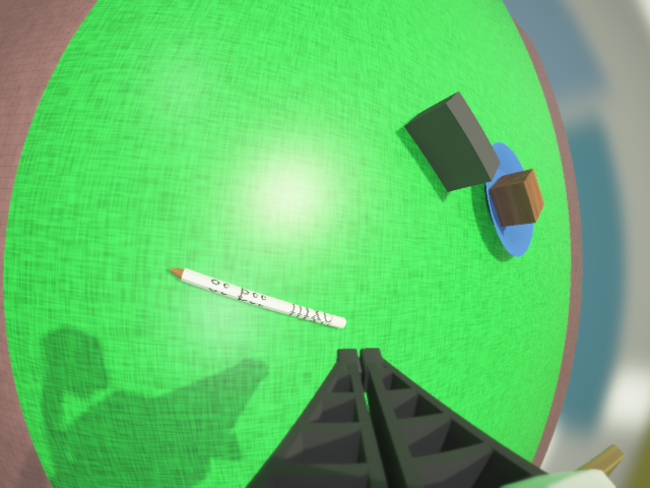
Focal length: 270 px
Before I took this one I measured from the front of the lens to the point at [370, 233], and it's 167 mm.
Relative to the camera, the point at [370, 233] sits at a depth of 167 mm.
